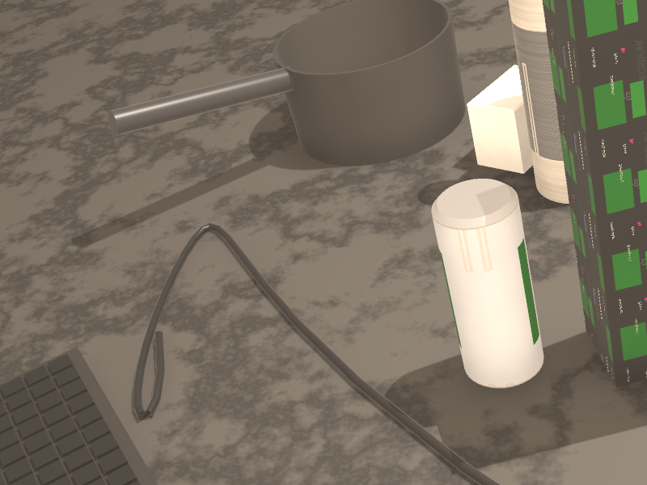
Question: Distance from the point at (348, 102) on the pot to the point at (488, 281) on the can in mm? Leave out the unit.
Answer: 350

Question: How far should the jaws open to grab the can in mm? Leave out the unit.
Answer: 51

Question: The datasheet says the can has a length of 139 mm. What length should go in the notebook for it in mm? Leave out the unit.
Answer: 139

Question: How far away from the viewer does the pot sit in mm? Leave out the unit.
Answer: 978

